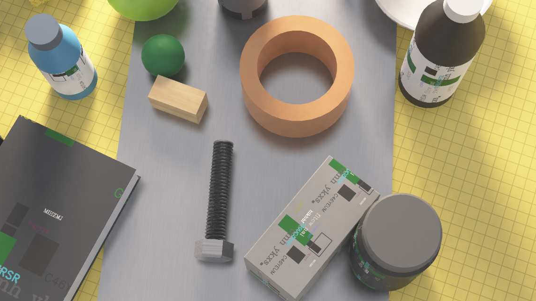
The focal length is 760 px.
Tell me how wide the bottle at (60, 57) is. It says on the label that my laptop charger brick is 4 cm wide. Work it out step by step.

Distance from the camera ≈ 69.4 cm
Edge pixels: (39, 71), (79, 42)
Size in pixels = sqrt((79 - 39)^2 + (71 - 42)^2) = 49 px
Real size = distance from the camera * size in pixels / focal length = 69.4 * 49 / 760 = 4.5 cm
